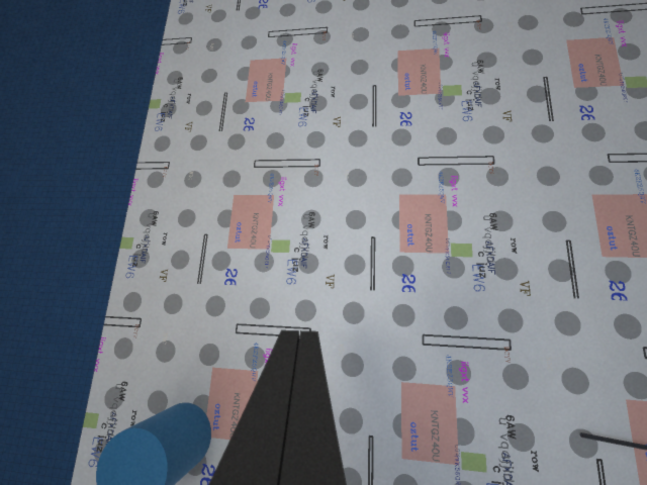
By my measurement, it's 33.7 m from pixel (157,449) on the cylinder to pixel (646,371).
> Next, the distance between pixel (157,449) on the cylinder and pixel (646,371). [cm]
33.7 m can't be right. It looks like about 33.7 cm.
